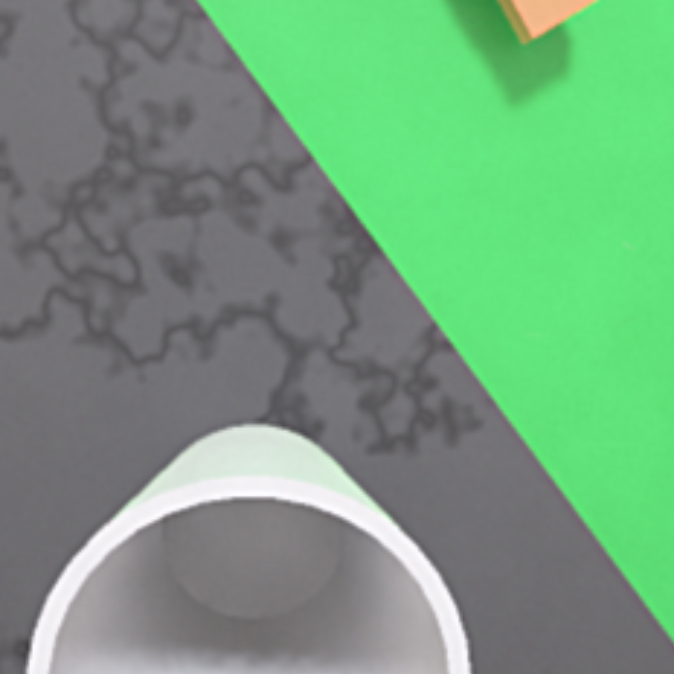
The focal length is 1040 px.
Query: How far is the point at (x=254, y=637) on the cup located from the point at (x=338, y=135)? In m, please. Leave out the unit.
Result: 0.11
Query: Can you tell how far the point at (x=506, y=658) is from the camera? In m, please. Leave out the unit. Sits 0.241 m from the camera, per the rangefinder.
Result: 0.241
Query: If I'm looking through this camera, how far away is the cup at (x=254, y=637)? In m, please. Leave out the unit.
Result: 0.223
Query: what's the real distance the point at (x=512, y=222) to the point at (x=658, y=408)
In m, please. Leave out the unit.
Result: 0.054
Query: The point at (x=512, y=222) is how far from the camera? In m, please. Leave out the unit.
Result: 0.231
